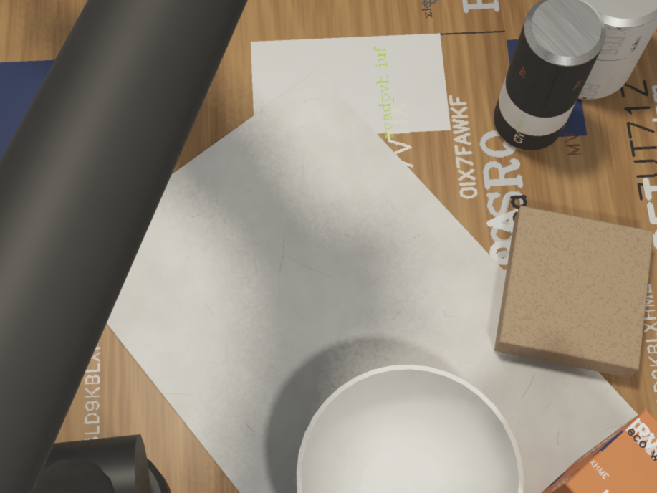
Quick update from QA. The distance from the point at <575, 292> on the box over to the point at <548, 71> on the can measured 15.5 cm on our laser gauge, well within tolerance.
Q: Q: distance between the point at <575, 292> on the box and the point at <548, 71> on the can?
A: 15.5 cm.
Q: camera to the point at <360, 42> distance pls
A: Approx. 85.5 cm.
